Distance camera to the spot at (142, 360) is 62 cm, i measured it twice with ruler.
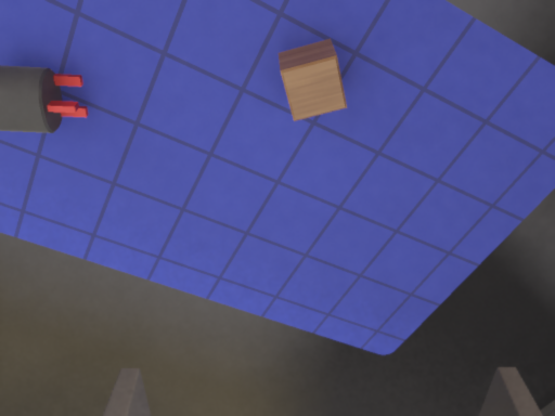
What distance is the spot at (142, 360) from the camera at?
Depth: 62 cm.
